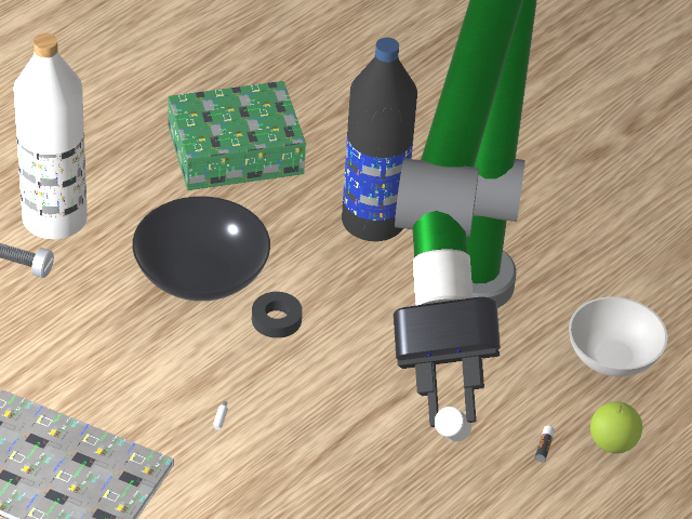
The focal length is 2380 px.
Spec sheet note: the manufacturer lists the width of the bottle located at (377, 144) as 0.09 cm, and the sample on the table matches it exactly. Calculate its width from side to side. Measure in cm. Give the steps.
0.09 cm can't be right, so I'll go by the picture.
Distance ~ 312.1 cm
Edge pixels: (348, 137), (412, 141)
Size in the image = sqrt((412 - 348)**2 + (141 - 137)**2) = 64 px
Actual size = distance * size in the image / focal length = 312.1 * 64 / 2380 = 8.4 cm
